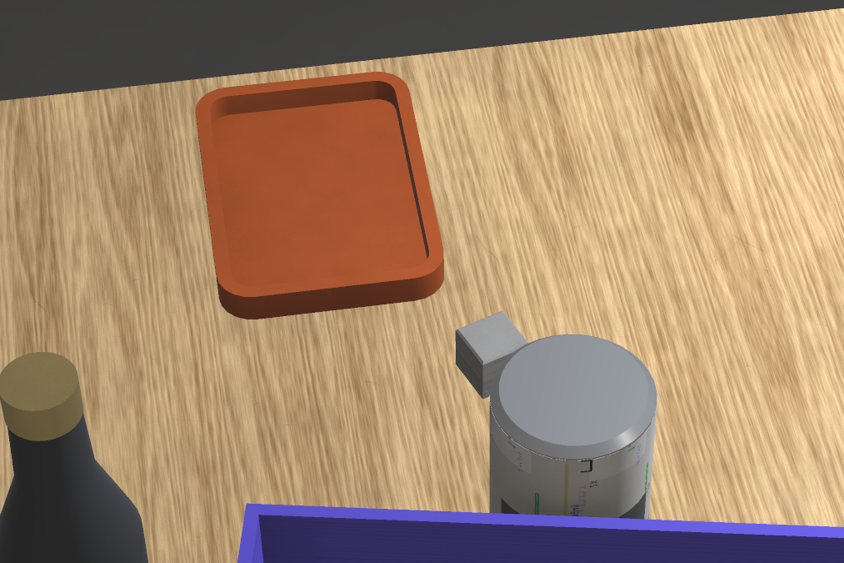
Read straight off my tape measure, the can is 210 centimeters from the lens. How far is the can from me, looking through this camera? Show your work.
Distance from the camera = 210.0 cm (as stated)
So the depth is 210.0 cm.
